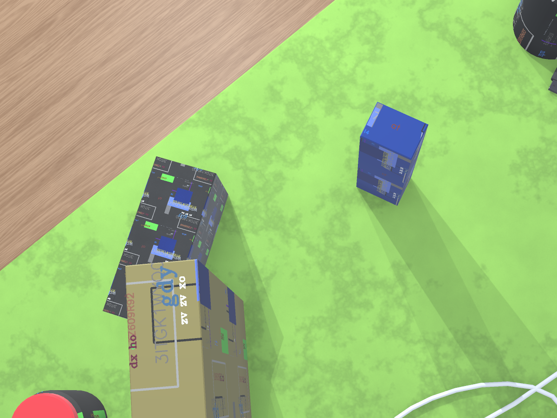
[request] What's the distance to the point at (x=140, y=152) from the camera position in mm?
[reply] 1841
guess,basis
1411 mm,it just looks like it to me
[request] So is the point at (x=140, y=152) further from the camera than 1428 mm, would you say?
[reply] yes
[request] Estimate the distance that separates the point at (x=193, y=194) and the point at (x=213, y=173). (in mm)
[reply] 29
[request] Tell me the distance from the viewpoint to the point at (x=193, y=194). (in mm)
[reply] 840
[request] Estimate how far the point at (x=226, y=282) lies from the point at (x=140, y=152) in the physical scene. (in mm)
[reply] 977
